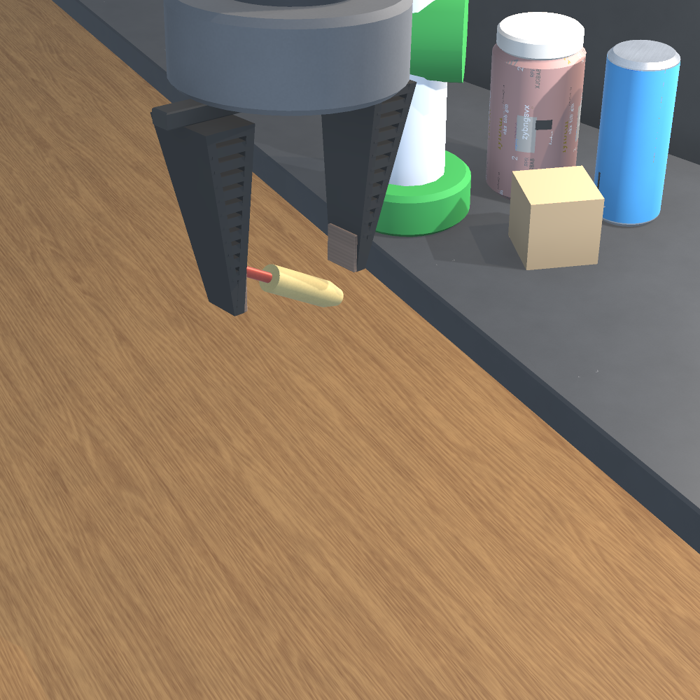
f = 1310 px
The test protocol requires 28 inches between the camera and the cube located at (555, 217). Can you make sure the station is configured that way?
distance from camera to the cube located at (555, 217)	37.1 inches
